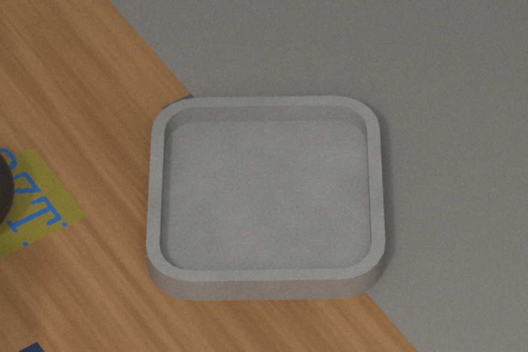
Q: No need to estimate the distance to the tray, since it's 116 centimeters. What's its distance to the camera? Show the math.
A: Distance from the camera = 116.0 cm (from the question)
Answer: 116.0 cm
